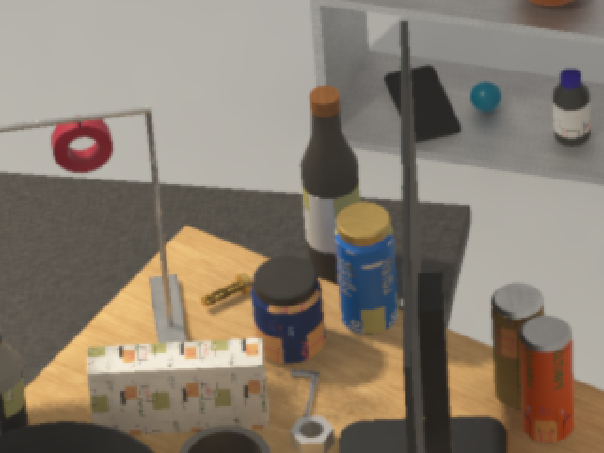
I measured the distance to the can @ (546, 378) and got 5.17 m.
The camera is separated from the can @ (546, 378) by 5.17 m.
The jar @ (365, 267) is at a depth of 5.32 m.
